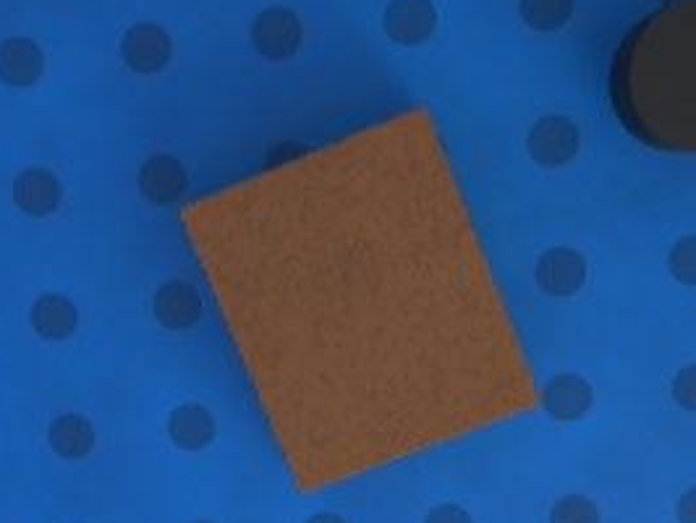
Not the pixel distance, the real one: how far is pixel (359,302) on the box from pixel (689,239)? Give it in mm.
around 129 mm
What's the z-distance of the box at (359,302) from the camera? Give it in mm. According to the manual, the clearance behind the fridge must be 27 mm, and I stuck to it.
around 348 mm
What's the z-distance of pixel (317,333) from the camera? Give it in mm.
around 349 mm
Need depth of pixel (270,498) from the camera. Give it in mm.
around 385 mm
